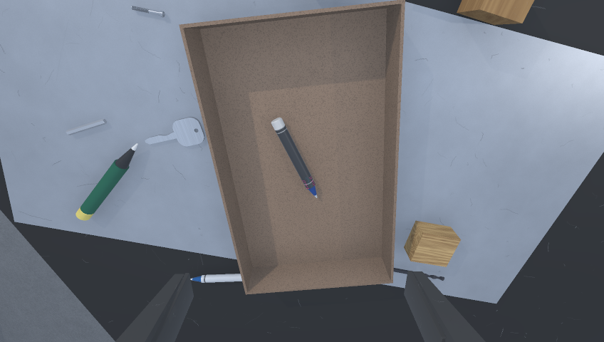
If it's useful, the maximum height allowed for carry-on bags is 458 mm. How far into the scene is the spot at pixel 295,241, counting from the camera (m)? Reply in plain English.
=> The depth is 0.338 m.
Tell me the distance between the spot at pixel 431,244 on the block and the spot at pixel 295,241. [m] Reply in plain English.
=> I get 0.148 m.
